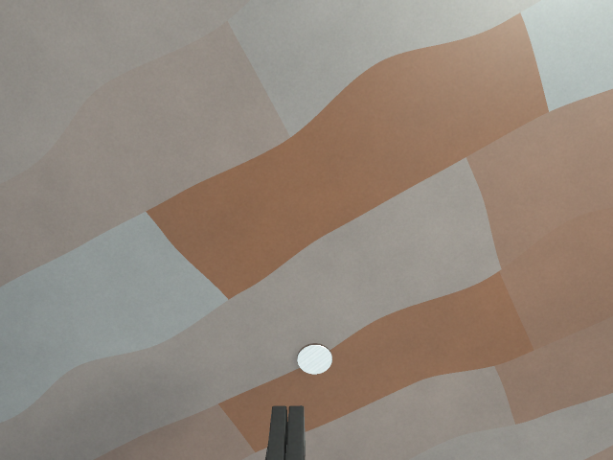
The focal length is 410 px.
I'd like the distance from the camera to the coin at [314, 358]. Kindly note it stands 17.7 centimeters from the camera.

17.7 centimeters

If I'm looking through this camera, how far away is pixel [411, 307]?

17.1 centimeters

